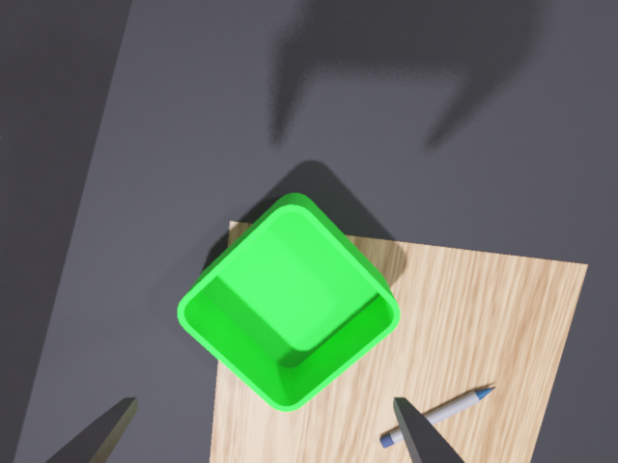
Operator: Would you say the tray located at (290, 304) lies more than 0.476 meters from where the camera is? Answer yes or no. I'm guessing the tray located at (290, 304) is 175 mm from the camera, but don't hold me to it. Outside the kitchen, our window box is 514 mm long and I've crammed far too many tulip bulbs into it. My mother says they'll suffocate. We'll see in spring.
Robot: No
